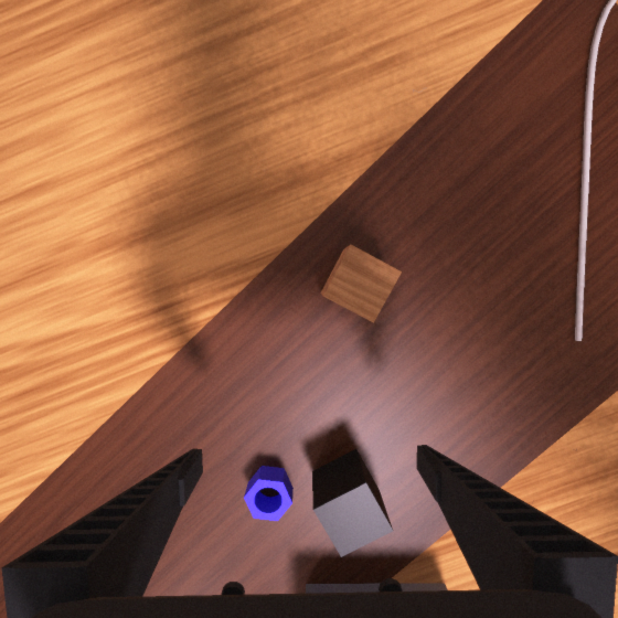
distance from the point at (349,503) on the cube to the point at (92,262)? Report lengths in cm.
20.2 centimetres
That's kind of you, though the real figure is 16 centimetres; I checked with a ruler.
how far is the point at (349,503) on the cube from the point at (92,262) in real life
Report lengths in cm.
16 centimetres
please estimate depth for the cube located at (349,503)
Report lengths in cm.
12.9 centimetres
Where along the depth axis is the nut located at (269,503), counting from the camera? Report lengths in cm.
15.2 centimetres
